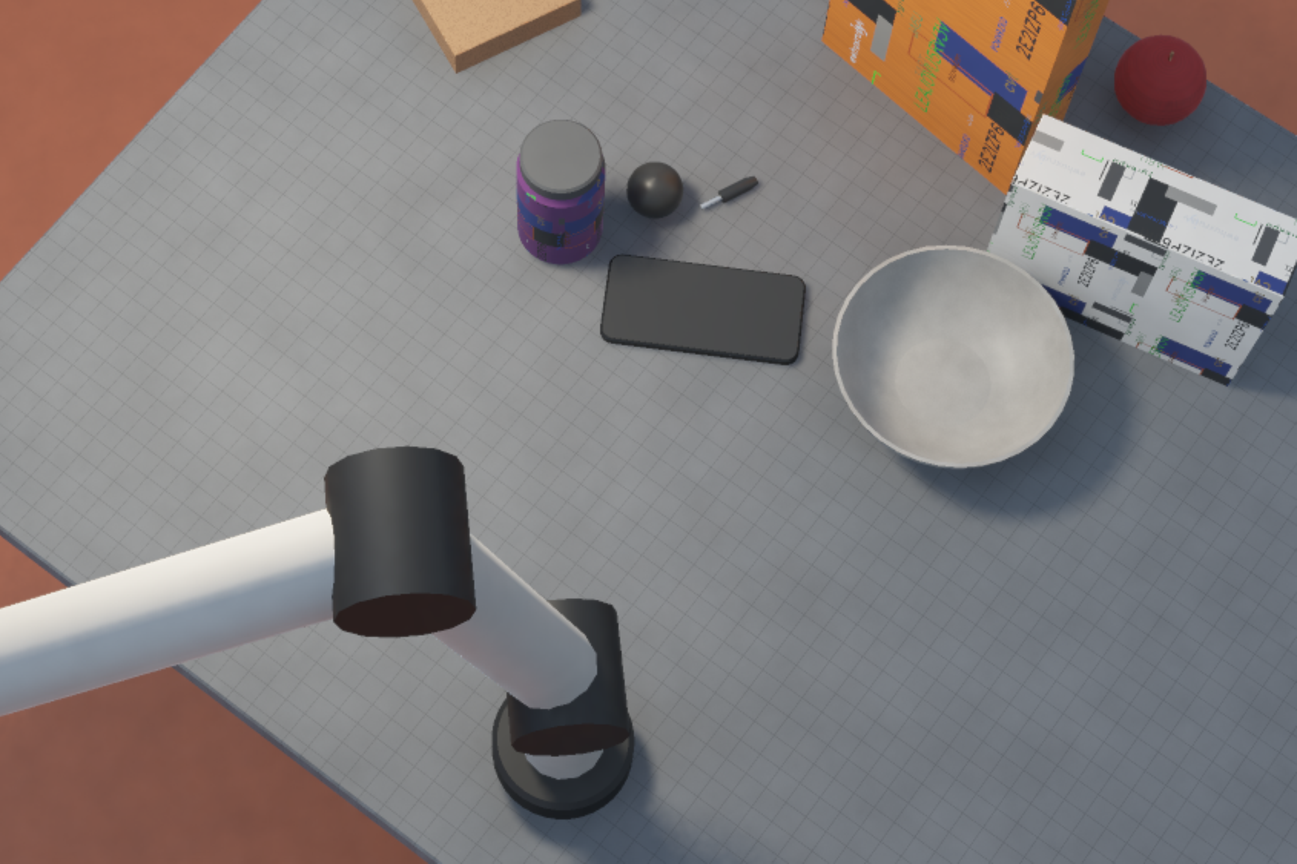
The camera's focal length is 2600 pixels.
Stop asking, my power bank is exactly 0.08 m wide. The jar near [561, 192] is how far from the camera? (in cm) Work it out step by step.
Actual size: about 6.1 cm
Opposite edges: (518, 191), (603, 191)
Apparent size = 603 - 518 = 85 px
Distance from the camera = focal length * actual size / apparent size = 2600 * 6.1 / 85 = 186.6 cm
